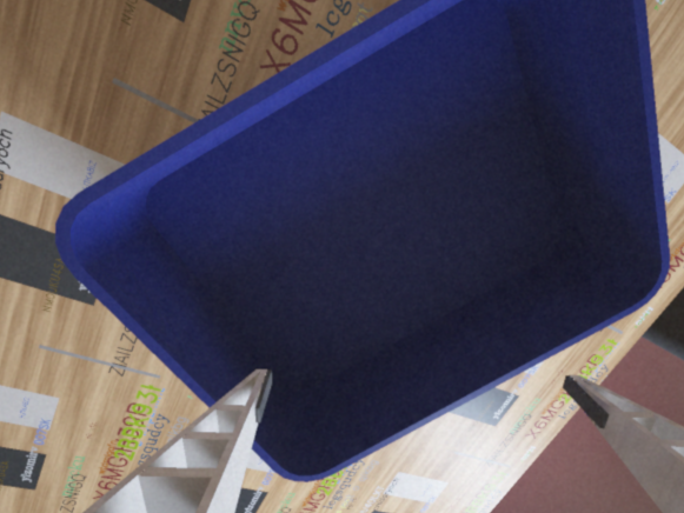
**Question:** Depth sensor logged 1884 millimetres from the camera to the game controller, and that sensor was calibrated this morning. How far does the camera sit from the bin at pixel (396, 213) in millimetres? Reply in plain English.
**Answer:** Close to 194 mm.

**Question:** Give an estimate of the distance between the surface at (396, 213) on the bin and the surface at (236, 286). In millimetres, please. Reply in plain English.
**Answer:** About 108 mm, straight-line.

